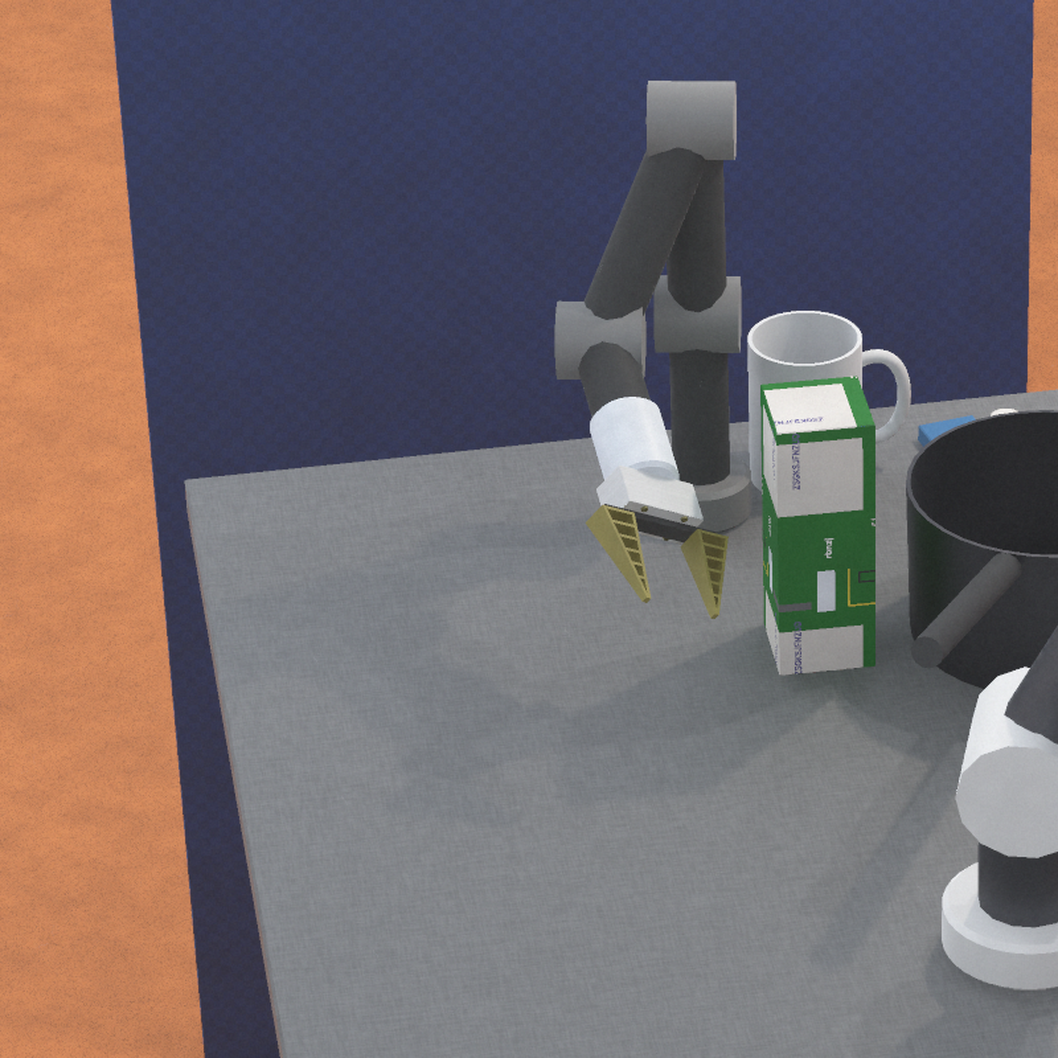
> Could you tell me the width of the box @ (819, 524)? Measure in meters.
0.08 metres
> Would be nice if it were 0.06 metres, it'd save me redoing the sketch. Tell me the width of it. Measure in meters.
0.08 metres
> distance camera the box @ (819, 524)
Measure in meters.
3.33 metres
